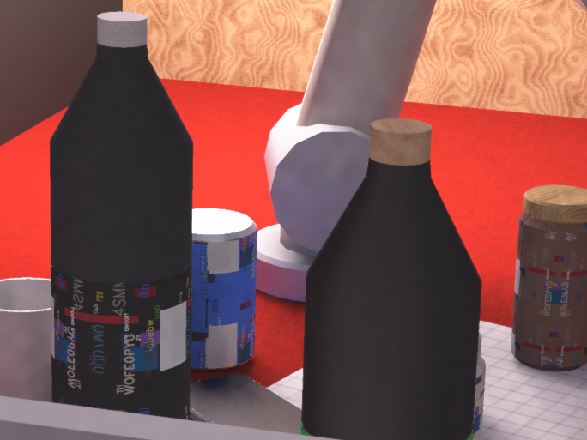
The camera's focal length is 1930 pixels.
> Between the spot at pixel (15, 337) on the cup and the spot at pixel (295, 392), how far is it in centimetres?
Approx. 22.1cm.
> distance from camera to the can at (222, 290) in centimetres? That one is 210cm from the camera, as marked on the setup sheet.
210cm.
